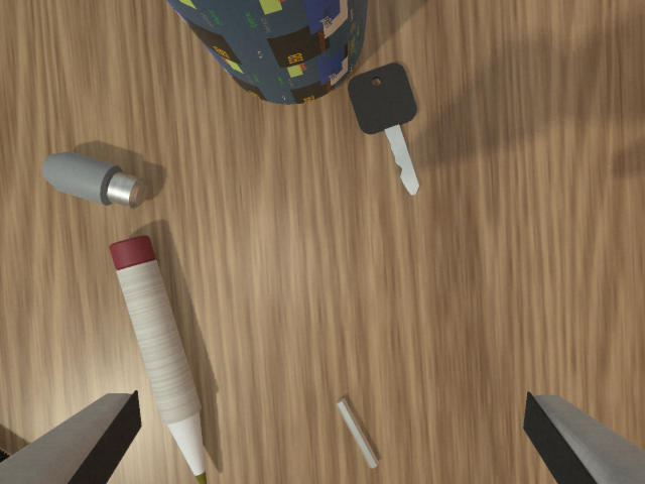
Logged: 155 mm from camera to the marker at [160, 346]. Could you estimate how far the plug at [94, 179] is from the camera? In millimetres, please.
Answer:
152 mm
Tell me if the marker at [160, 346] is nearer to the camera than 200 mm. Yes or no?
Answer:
yes
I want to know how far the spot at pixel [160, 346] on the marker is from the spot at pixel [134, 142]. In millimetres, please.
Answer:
71 mm
